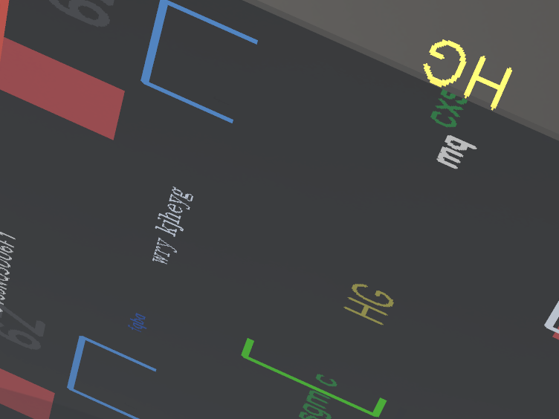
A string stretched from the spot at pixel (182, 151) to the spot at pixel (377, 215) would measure 42 mm.
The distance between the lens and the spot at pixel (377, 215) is 607 mm.
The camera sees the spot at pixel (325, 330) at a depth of 662 mm.
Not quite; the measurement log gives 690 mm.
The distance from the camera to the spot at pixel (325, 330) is 690 mm.
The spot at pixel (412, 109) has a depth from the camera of 590 mm.
